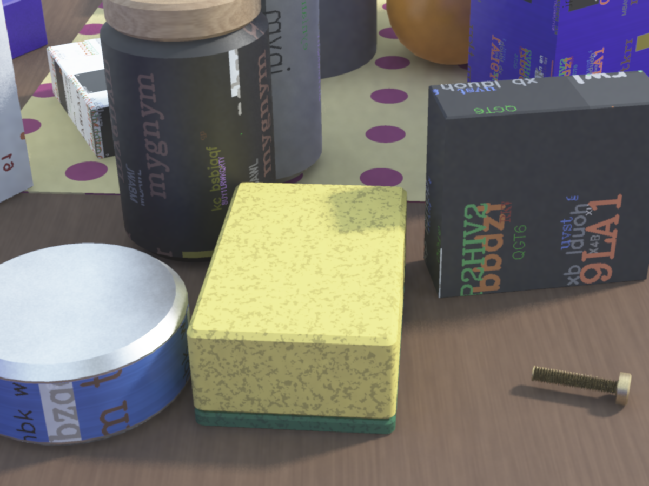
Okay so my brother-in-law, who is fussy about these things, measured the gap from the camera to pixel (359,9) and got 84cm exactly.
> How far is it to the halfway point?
42cm
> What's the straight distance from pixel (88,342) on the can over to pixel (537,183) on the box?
23.2cm
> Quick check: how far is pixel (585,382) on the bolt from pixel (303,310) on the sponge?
13.4cm
